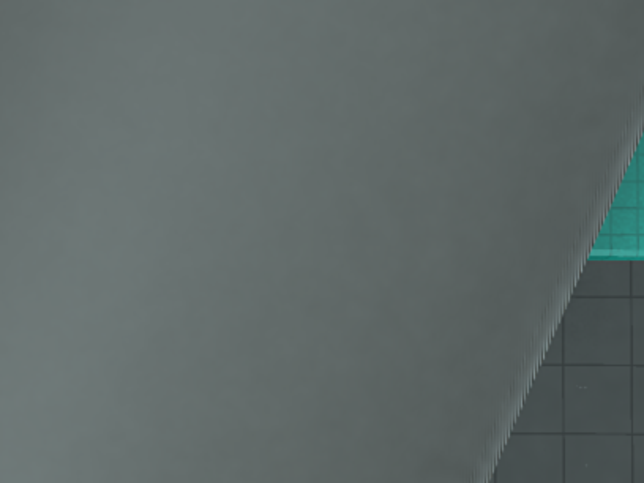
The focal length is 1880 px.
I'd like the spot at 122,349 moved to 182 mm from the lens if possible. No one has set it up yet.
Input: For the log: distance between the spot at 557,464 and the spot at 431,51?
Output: roughly 1416 mm
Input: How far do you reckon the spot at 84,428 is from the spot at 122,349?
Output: 7 mm or so.
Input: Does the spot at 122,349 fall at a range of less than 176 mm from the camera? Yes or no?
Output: Yes
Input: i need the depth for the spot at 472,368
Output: Roughly 169 mm.
